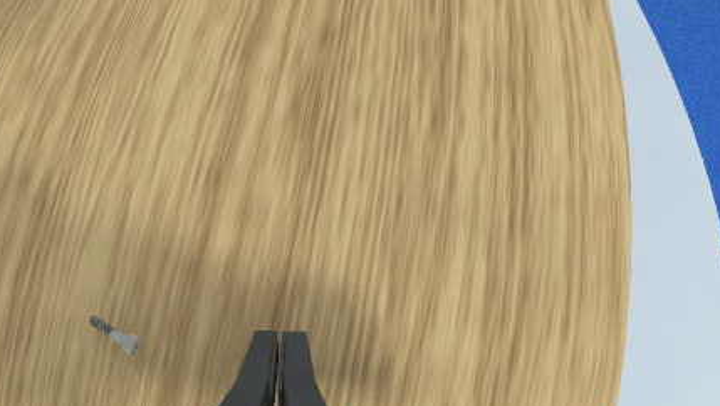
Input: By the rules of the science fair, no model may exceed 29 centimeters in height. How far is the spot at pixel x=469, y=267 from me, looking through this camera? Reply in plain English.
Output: 11.6 centimeters, roughly.
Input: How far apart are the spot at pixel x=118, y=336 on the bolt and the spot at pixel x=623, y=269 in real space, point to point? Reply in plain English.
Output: The distance is about 13.7 centimeters.
